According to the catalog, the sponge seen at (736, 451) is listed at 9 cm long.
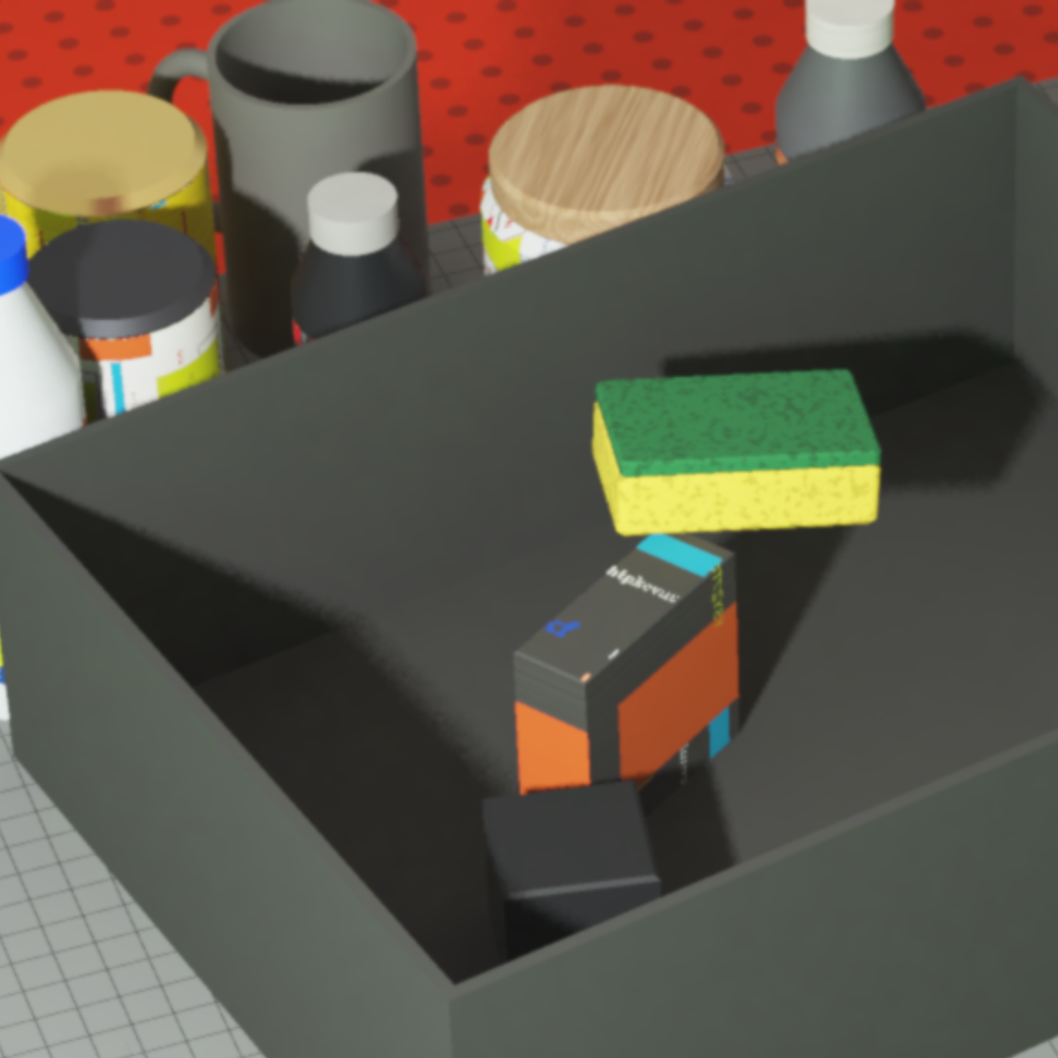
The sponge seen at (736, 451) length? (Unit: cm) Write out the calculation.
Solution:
Actual span = 9.0 cm (from the question)
Answer: 9.0 cm
